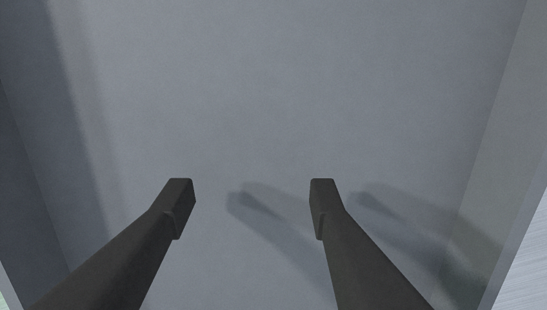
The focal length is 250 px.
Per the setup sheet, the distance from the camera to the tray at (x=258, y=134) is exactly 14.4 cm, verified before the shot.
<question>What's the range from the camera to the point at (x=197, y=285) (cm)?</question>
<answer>18.6 cm from the camera.</answer>
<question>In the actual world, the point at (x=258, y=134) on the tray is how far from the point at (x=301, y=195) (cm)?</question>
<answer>4.9 cm</answer>
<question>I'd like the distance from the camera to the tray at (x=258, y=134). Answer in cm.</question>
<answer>Depth: 14.4 cm.</answer>
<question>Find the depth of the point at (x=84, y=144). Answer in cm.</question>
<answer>It's 14.6 cm away.</answer>
